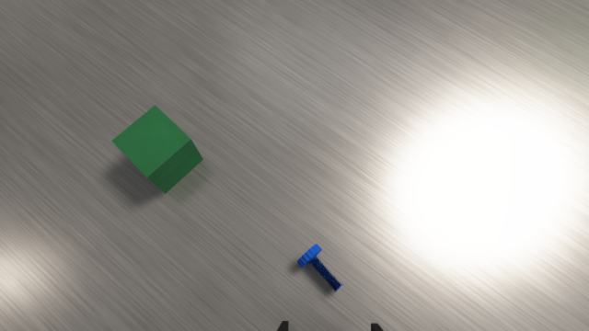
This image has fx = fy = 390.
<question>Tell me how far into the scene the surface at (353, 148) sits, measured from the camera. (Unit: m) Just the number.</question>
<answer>0.237</answer>
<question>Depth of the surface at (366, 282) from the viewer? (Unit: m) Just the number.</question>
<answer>0.21</answer>
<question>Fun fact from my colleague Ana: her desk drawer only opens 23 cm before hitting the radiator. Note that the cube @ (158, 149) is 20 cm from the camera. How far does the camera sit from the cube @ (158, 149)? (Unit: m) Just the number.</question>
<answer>0.2</answer>
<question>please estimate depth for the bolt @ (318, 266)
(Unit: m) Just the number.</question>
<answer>0.198</answer>
